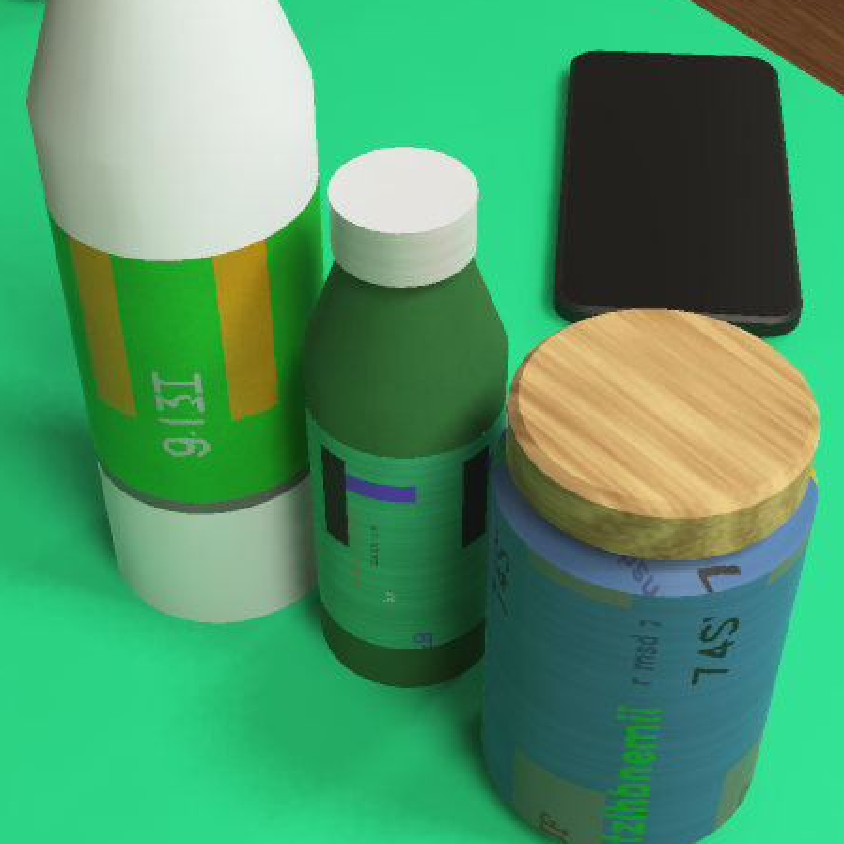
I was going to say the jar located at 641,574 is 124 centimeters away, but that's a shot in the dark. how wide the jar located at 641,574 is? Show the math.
Distance from the camera ≈ 31.5 cm
Endpoints: (489, 546), (791, 617)
Apparent size = √((791 − 489)² + (617 − 546)²) = 310 px
Focal length ≈ 1610 px
Physical size = distance from the camera × apparent size ÷ focal length = 31.5 × 310 ÷ 1610 = 6.1 cm
